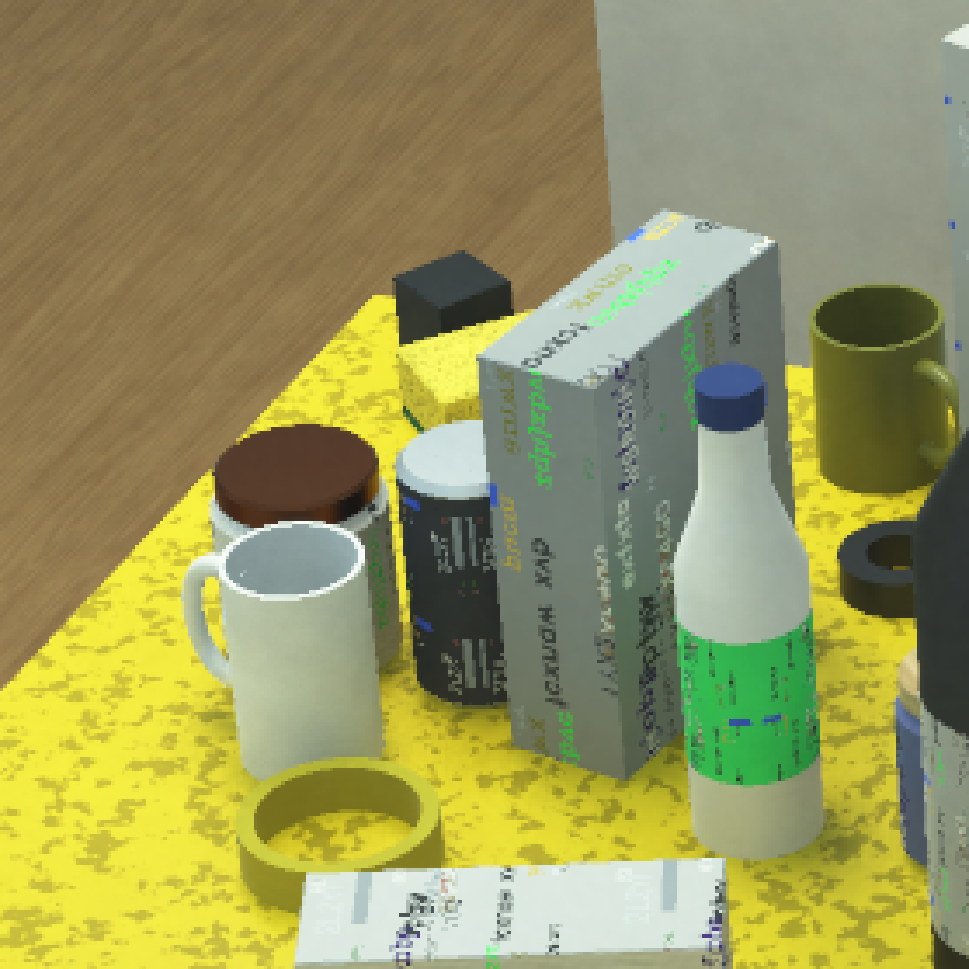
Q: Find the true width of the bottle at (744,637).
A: Approximately 0.06 m.
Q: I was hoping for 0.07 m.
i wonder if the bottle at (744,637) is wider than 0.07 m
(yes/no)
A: No.
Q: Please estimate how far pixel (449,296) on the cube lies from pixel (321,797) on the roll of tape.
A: Approximately 0.4 m.
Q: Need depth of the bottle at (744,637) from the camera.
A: Approximately 2.77 m.
